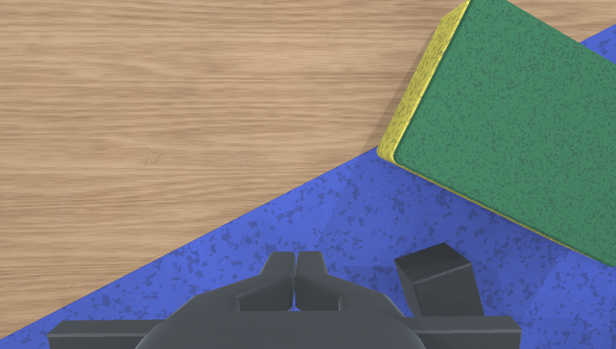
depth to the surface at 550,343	182 millimeters
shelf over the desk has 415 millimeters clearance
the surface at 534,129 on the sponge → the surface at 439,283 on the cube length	73 millimeters
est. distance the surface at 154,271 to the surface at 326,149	102 millimeters
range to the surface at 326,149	161 millimeters
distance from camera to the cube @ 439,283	144 millimeters
